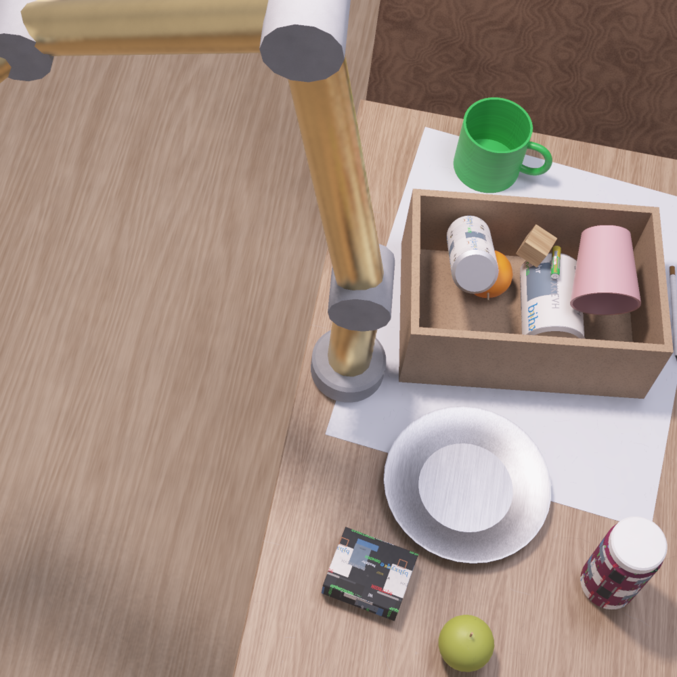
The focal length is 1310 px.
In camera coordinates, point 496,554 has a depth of 1.5 metres.
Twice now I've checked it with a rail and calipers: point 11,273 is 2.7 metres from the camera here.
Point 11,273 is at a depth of 2.7 metres.
